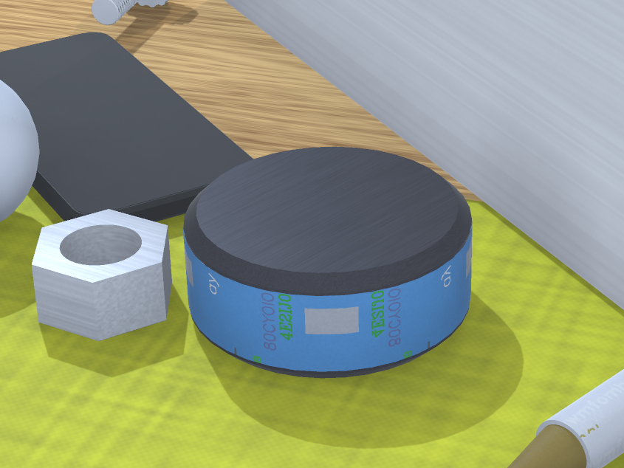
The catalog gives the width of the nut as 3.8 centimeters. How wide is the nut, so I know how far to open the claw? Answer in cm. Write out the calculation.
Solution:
True size: about 3.8 cm (from the question)
No estimate is needed, so the answer is 3.8 cm.
